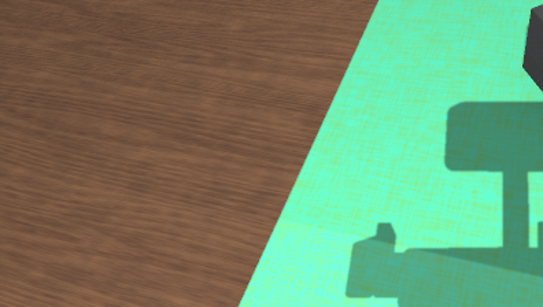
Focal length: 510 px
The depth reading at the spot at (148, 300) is 119cm.
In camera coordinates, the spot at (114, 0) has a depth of 196cm.
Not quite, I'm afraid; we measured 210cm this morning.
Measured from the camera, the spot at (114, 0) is 210cm away.
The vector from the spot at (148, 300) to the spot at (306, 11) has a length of 105cm.
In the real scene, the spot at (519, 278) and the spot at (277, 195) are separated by 104cm, point to point.
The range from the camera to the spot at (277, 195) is 134cm.
